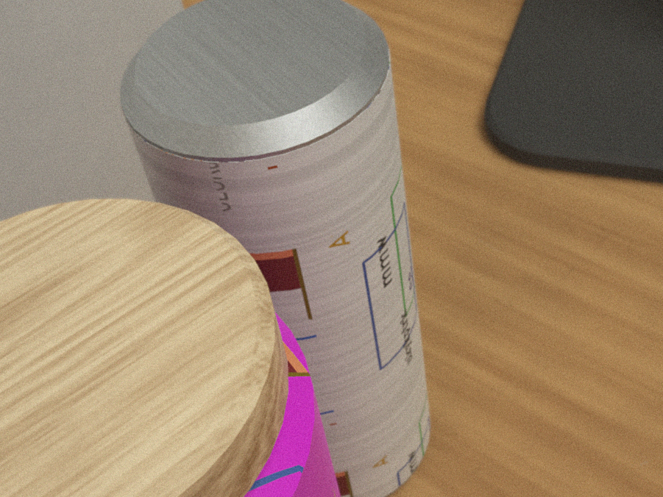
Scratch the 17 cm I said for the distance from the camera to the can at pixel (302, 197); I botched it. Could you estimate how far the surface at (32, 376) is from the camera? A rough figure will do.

13 cm

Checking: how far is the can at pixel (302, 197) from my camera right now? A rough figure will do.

19 cm

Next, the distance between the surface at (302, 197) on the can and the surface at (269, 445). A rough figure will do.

6 cm

